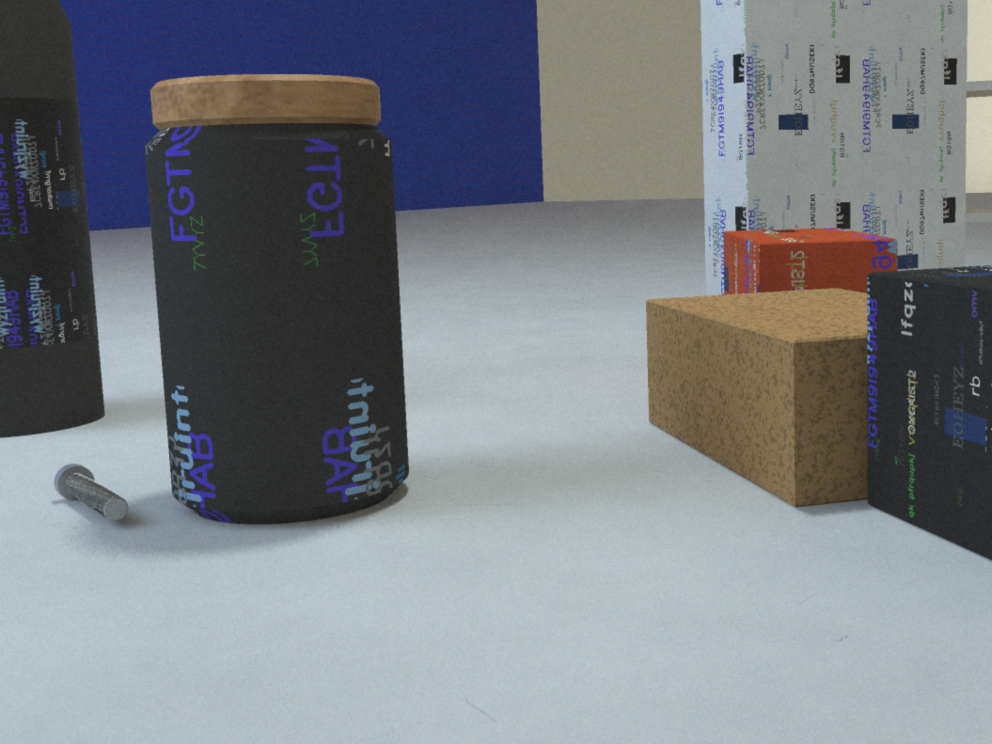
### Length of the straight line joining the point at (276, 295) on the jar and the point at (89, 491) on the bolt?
10 cm

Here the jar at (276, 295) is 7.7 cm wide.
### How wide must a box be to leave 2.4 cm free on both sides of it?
12.5 cm

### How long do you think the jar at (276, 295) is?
14.1 cm

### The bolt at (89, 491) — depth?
40.6 cm

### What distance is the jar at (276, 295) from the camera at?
37.7 cm

